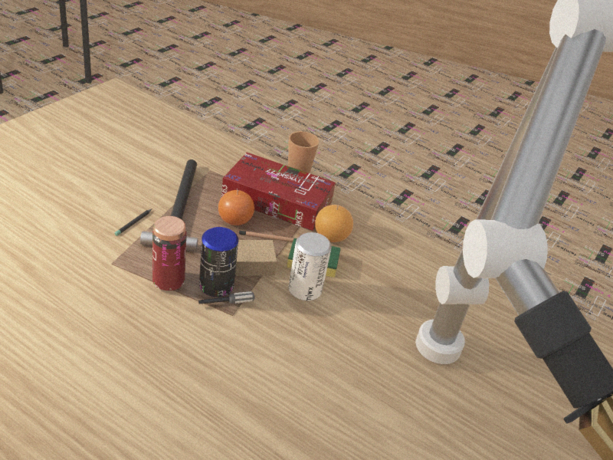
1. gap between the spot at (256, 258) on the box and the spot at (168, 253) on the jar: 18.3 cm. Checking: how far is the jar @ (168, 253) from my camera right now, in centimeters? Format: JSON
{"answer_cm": 120.4}
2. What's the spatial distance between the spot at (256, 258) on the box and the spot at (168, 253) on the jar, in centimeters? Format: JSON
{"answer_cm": 18.3}
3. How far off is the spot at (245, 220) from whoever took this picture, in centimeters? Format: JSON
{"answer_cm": 141.8}
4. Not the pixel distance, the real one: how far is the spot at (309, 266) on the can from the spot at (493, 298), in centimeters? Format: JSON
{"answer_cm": 40.3}
